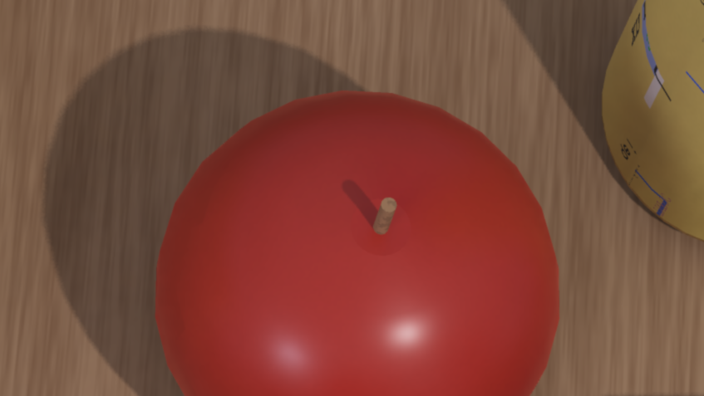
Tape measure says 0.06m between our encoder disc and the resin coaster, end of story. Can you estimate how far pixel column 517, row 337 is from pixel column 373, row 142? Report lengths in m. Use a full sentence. The straight-line distance between pixel column 373, row 142 and pixel column 517, row 337 is 0.04m.
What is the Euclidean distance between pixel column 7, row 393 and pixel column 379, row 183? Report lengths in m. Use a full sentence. Pixel column 7, row 393 and pixel column 379, row 183 are 0.087m apart.
